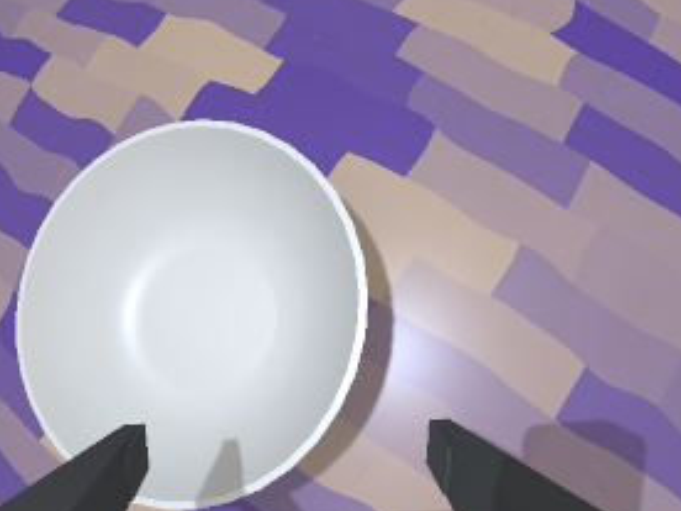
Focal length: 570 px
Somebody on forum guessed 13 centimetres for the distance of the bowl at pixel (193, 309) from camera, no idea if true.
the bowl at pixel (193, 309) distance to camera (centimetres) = 24.4
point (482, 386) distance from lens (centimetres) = 21.8
